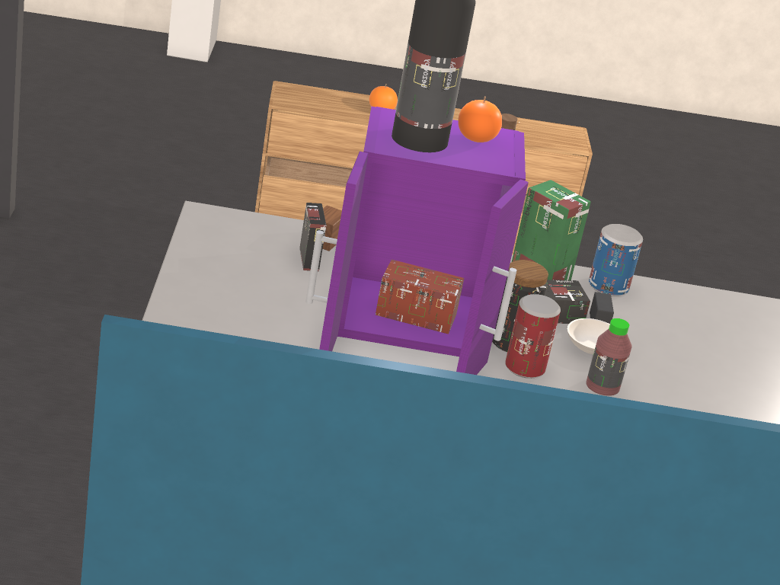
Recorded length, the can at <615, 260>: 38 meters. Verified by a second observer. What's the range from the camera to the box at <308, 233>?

Depth: 2.67 meters.

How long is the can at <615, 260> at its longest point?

Roughly 0.12 meters. The 38 meters figure must have the wrong number or unit.

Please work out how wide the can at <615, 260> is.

Looks like 0.07 meters.

